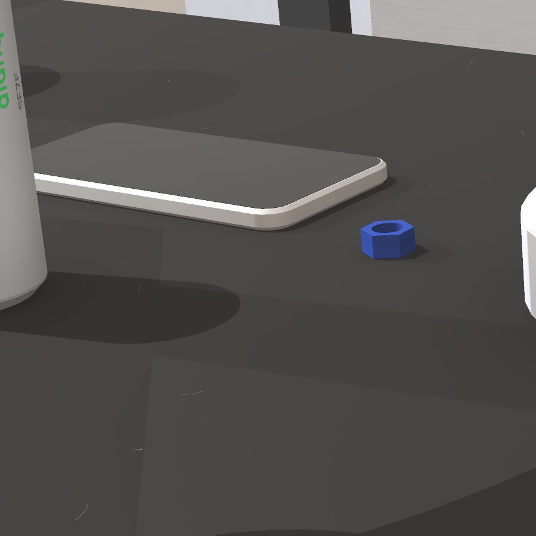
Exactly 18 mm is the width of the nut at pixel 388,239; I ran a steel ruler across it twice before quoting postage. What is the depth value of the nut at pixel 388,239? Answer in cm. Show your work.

Actual size = 1.8 cm (from the question)
Edges: (361, 241), (414, 238)
Size in the image = sqrt((414 - 361)**2 + (241 - 238)**2) = 53 px
Focal length ~ 1960 px
Distance = focal length * actual size / size in the image = 1960 * 1.8 / 53 = 66.6 cm
